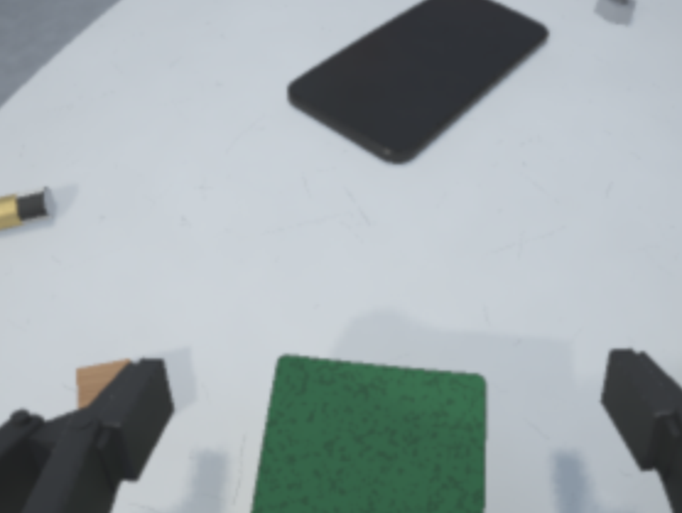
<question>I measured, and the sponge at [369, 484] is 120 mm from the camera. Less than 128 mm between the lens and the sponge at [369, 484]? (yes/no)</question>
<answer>yes</answer>
